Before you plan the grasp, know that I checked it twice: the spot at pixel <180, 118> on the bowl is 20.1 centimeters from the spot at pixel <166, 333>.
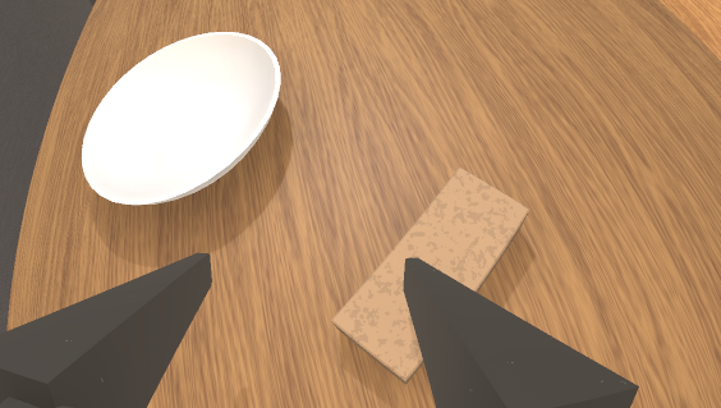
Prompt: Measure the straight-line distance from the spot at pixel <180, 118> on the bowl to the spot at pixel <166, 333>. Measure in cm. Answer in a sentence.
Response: The spot at pixel <180, 118> on the bowl and the spot at pixel <166, 333> are 20.1 centimetres apart.

